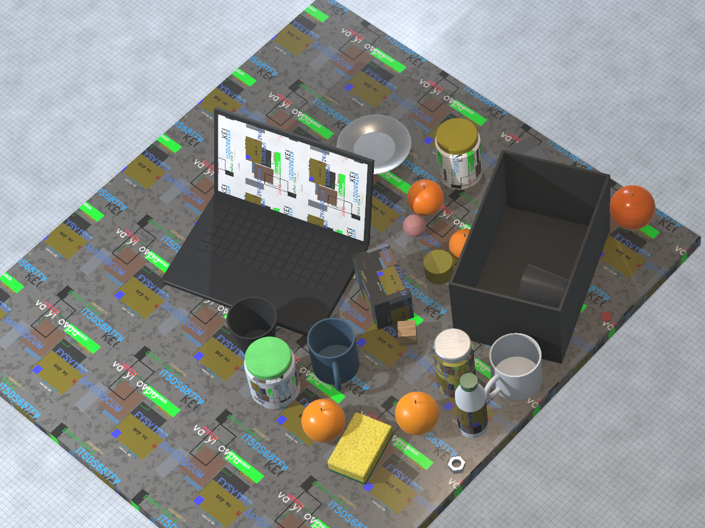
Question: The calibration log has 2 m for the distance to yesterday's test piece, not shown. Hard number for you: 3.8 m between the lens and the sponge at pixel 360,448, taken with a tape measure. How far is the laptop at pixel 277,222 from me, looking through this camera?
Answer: 4.11 m

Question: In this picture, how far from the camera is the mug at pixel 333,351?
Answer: 3.95 m

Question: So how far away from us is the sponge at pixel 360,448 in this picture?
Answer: 3.8 m

